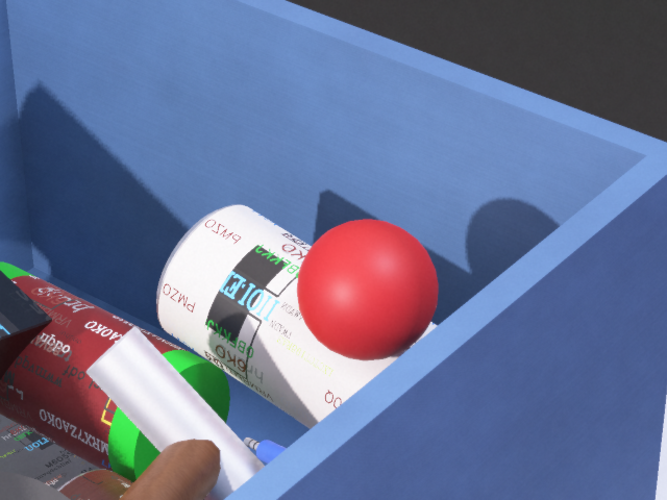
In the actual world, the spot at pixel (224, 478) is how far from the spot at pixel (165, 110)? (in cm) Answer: 26.4 cm or so.
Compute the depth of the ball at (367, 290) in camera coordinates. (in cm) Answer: 82.4 cm or so.
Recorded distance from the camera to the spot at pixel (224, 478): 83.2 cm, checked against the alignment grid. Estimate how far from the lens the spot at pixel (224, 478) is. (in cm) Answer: It's 83.2 cm, as stated.
